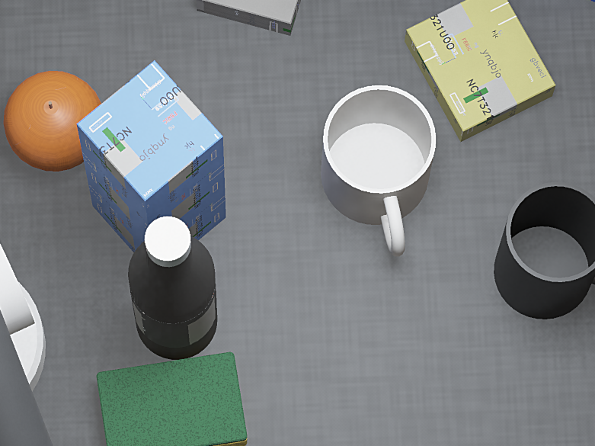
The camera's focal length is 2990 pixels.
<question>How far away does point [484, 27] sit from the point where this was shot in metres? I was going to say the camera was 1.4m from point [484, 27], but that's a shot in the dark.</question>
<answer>2.22m</answer>
